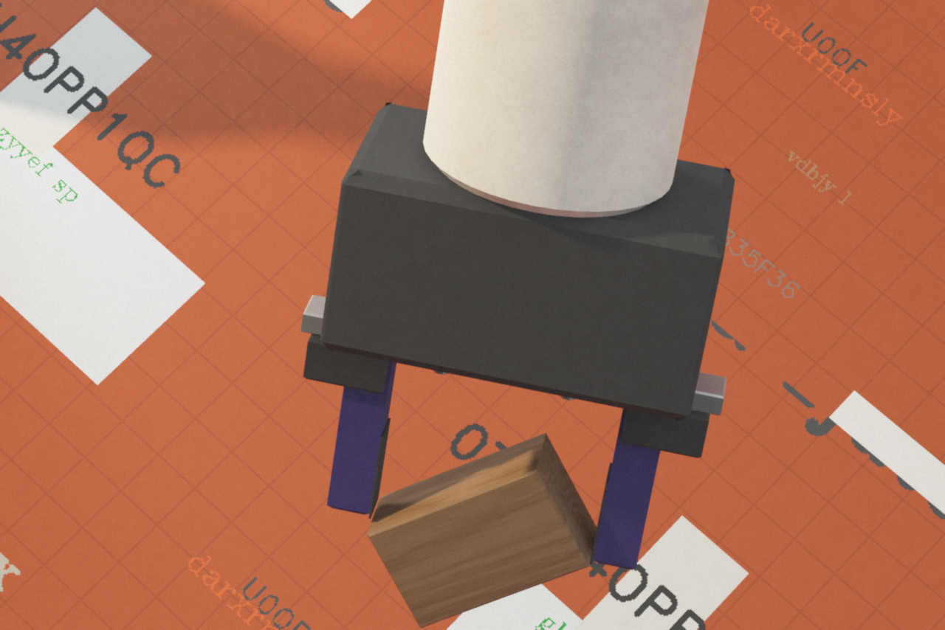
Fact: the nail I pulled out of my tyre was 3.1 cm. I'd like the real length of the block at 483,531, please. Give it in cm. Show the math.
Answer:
Depth ≈ 70.9 cm
Edges: (386, 569), (578, 495)
Size in the image = √((578 - 386)² + (569 - 495)²) = 206 px
Focal length ≈ 2550 px
Real size = depth × size in the image / focal length = 70.9 × 206 / 2550 = 5.7 cm
